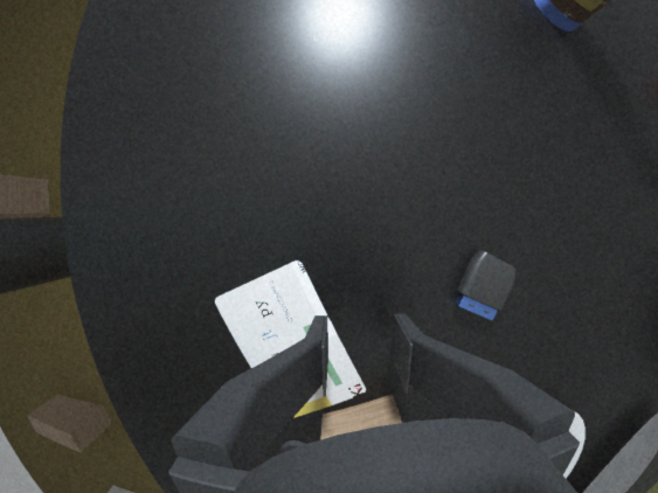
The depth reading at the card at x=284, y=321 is 5.9 inches.
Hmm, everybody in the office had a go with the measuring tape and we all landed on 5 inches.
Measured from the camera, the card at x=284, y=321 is 5 inches away.
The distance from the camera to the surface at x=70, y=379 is 37.9 inches.
